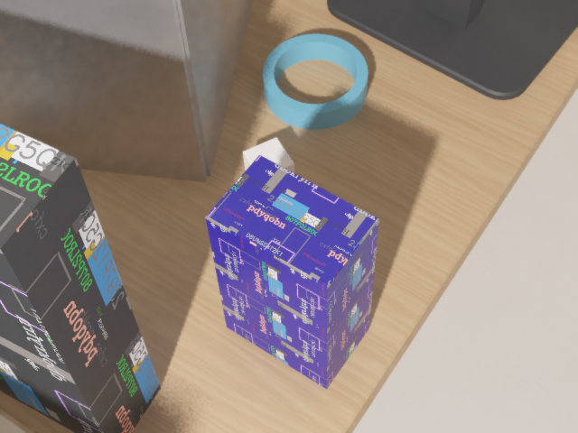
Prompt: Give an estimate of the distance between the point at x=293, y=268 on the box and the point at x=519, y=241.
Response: ~117.9cm

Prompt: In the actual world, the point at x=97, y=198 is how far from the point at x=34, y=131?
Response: ~7.7cm

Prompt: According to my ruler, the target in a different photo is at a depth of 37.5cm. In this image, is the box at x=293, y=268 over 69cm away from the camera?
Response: no

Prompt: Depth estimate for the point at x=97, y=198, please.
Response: ~81.2cm

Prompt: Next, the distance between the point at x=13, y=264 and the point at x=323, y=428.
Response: ~31.6cm

